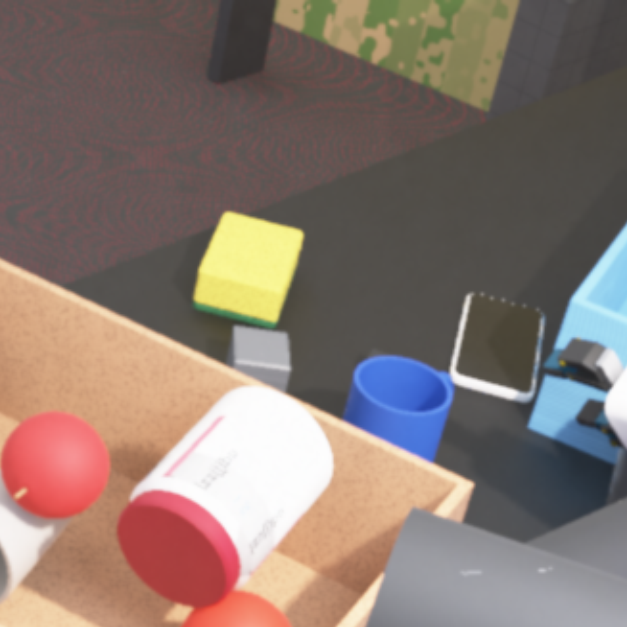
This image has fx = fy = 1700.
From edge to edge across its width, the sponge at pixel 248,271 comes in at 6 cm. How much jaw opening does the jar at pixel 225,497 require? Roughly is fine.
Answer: 7 cm
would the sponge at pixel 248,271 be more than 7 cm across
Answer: No
